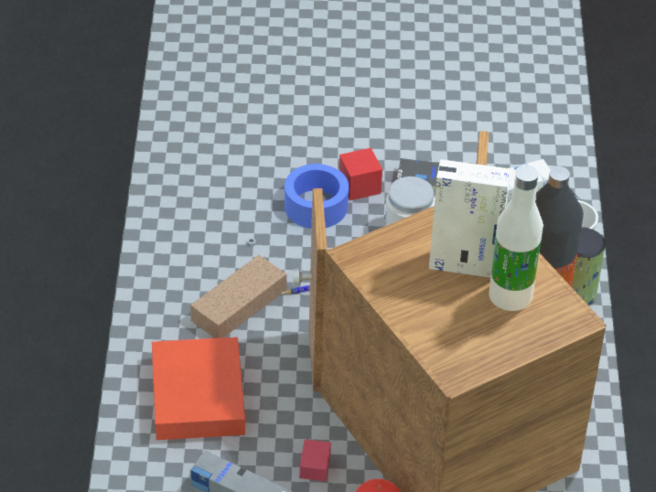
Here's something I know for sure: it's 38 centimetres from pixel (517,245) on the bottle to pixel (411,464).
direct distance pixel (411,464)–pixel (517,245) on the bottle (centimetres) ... 38
